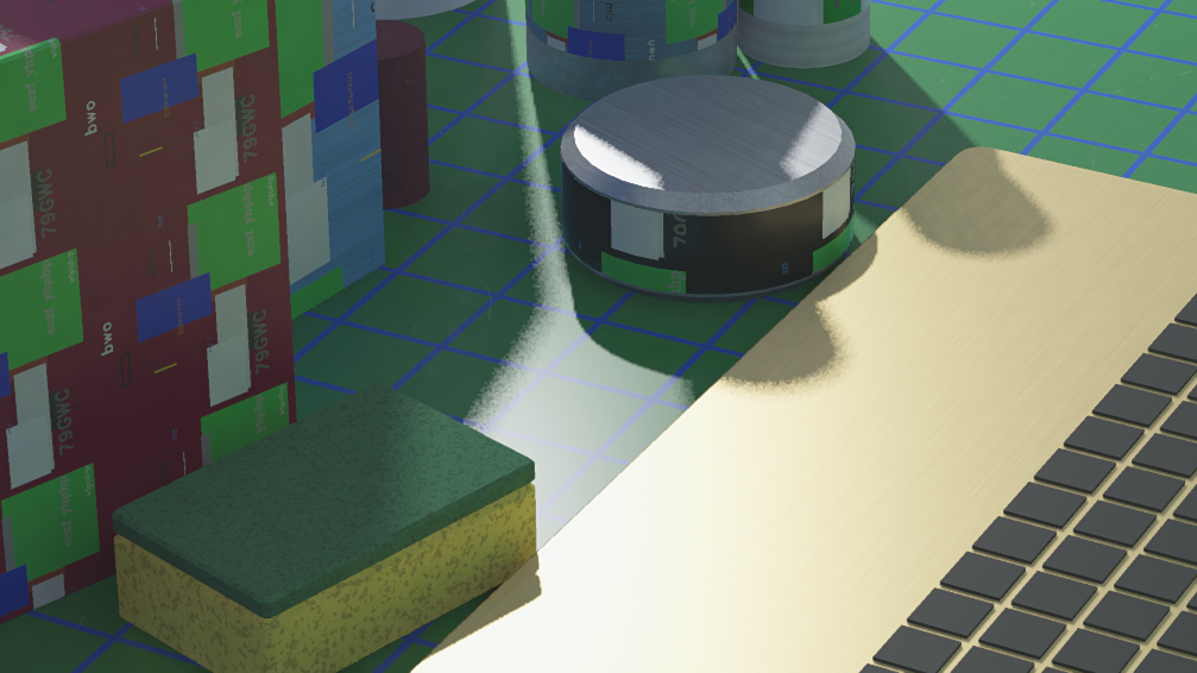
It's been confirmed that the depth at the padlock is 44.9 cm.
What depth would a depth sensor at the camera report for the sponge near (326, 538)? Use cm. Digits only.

101.7

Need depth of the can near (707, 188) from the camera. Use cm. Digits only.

117

